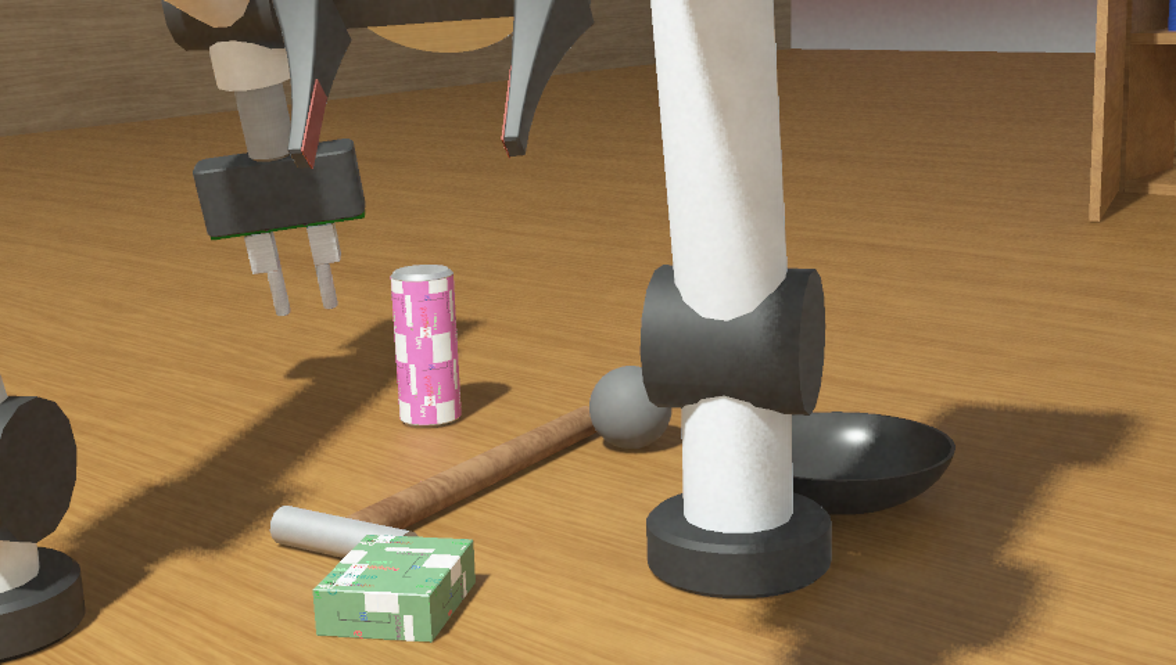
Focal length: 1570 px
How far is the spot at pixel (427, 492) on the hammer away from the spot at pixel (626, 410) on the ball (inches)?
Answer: Roughly 7.6 inches.
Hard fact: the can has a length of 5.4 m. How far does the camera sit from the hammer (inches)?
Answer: Depth: 43.8 inches.
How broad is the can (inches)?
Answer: roughly 2 inches
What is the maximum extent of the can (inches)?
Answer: About 5.4 inches, going by the photo. Is 5.4 m a typo?
